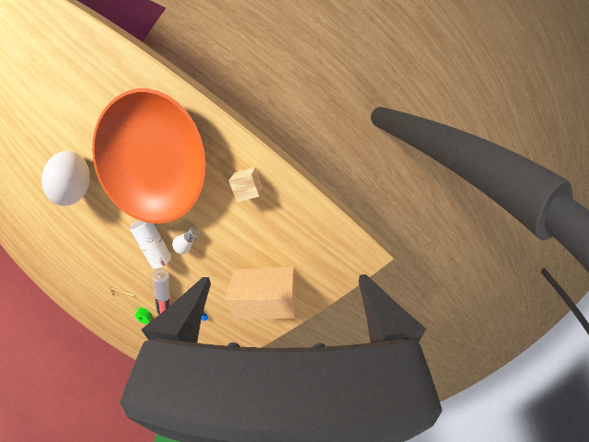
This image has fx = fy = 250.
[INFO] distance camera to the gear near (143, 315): 29.5 cm.
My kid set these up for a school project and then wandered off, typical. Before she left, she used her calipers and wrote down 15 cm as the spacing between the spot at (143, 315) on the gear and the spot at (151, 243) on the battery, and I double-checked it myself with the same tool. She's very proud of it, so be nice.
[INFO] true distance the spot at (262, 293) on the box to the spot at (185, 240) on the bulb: 8.4 cm.
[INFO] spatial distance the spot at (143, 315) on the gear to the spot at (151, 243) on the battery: 15 cm.
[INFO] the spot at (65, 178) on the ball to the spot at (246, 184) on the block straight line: 16.6 cm.
